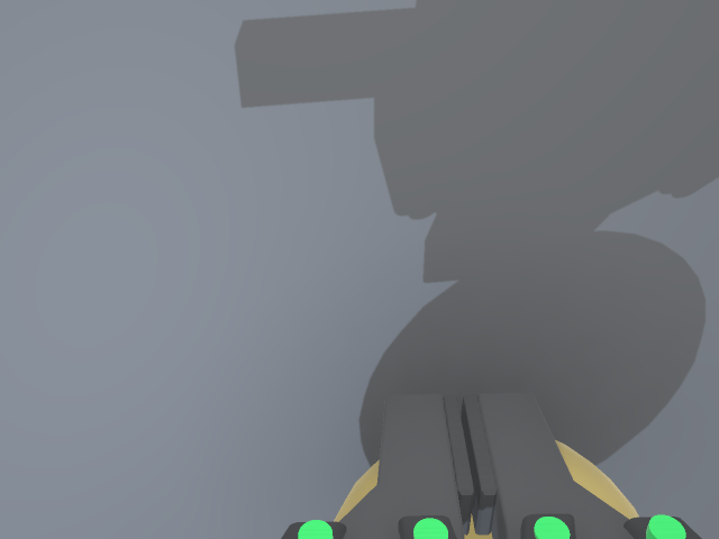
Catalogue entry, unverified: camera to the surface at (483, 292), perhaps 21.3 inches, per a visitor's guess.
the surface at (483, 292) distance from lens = 5.3 inches.
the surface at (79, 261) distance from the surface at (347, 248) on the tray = 1.9 inches.
